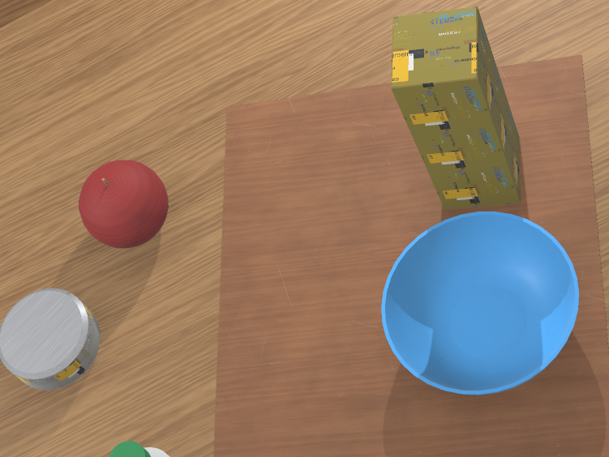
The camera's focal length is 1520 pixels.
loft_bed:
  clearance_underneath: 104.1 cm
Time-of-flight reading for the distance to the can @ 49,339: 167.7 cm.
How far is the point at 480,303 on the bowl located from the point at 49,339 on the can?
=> Going straight from the point at 480,303 on the bowl to the point at 49,339 on the can covers 47.5 cm.
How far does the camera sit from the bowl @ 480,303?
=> The bowl @ 480,303 has a depth from the camera of 159.1 cm.
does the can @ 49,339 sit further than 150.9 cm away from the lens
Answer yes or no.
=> Yes.
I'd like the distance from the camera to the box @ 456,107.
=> The distance between the lens and the box @ 456,107 is 146.7 cm.
